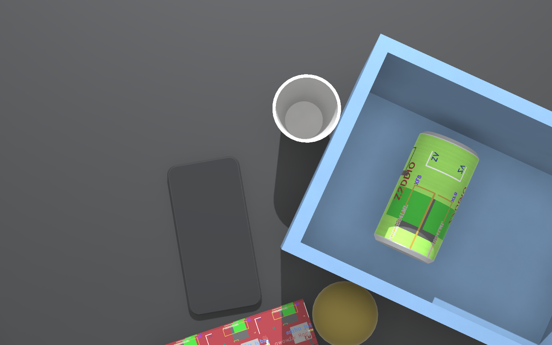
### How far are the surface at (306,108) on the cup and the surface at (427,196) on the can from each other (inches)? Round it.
Approx. 6 inches

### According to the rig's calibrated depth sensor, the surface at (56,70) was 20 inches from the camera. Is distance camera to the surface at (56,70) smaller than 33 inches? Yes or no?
Yes

